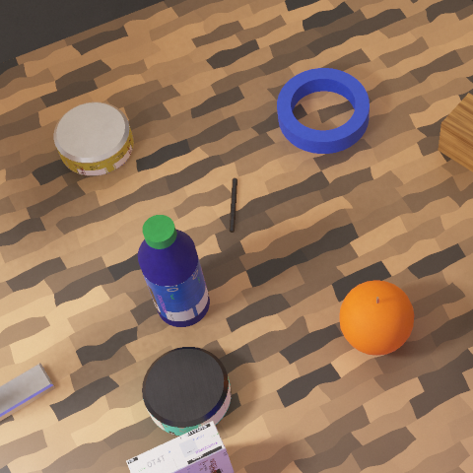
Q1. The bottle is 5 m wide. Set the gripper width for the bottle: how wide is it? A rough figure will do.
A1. About 5 centimetres, going by the photo. Is 5 m a typo?

